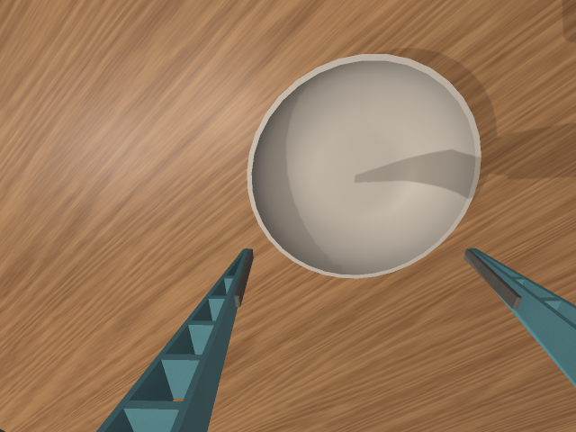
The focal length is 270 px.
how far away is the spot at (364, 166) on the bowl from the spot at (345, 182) 1.7 centimeters
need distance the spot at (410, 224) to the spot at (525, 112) 10.2 centimeters
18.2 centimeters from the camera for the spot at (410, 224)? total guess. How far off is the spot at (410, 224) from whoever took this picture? 19.9 centimeters
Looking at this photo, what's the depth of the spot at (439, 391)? 29.1 centimeters
